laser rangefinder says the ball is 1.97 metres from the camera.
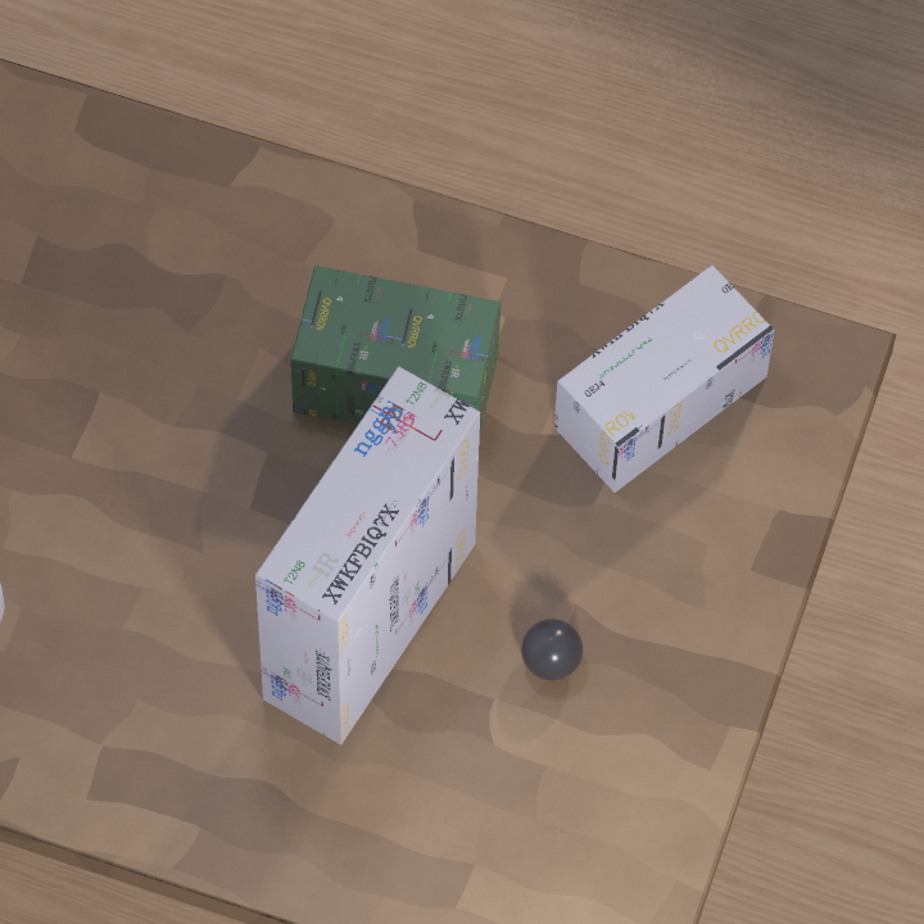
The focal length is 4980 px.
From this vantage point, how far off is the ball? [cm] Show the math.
Distance from the camera ≈ 197.0 cm (from the question)
Answer: 197.0 cm
